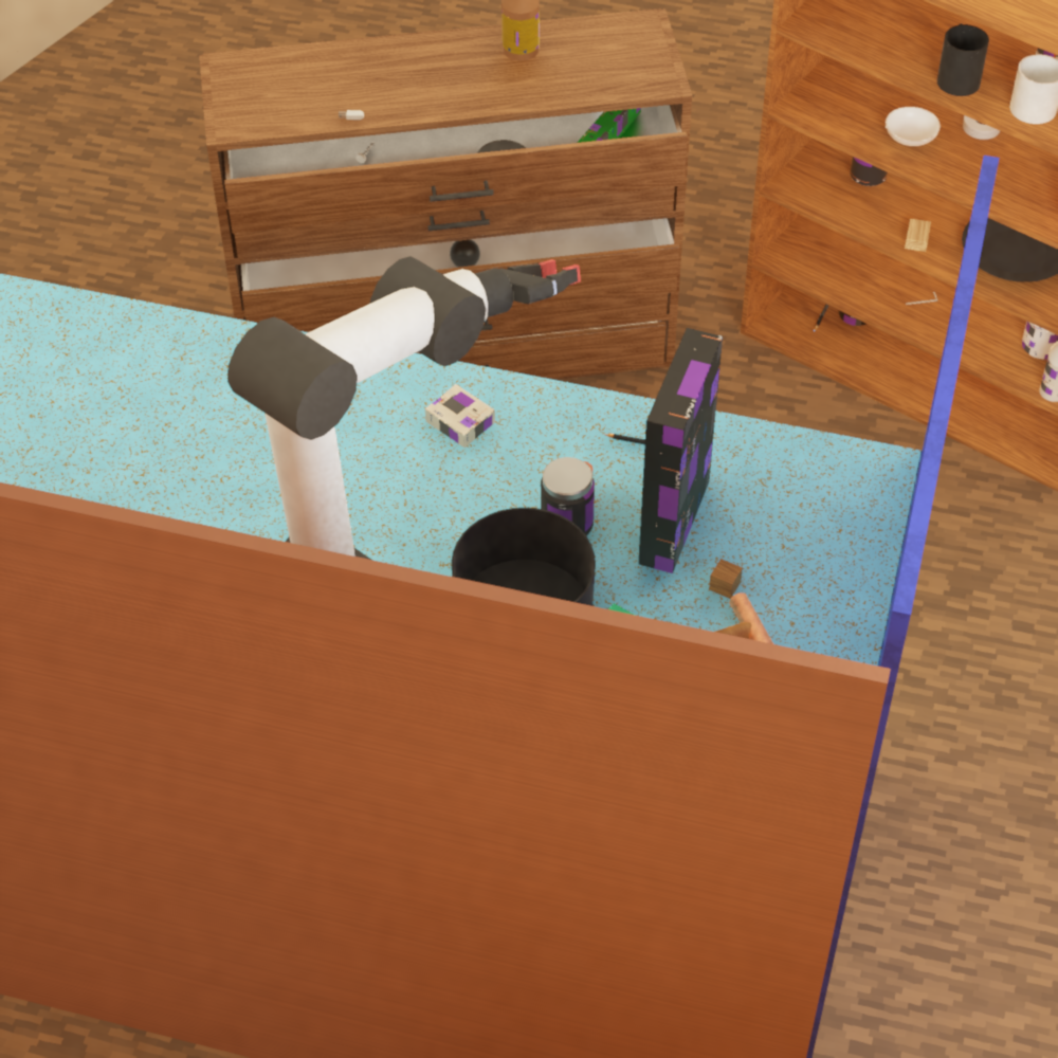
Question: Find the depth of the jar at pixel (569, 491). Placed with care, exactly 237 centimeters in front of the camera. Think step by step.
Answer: Distance ≈ 237.0 cm (as stated)
There's nothing to calculate: the depth is 237.0 cm.
